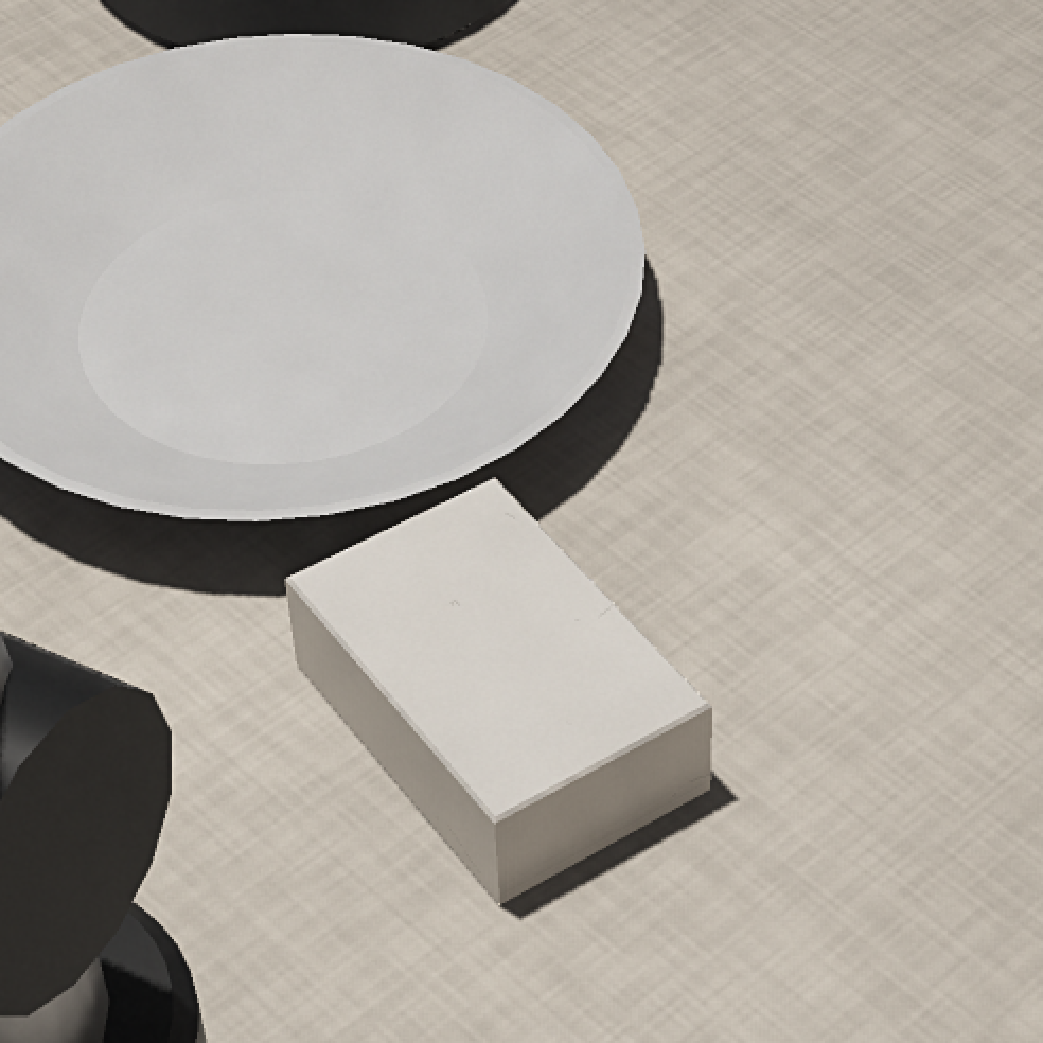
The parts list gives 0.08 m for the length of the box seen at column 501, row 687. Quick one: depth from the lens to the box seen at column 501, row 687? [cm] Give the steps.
True span: about 8.0 cm (your figure)
Edges: (377, 535), (628, 833)
Span in pixels = sqrt((628 - 377)^2 + (833 - 535)^2) = 390 px
Focal length: about 2900 px
Distance from the camera = focal length * true span / span in pixels = 2900 * 8.0 / 390 = 59.5 cm
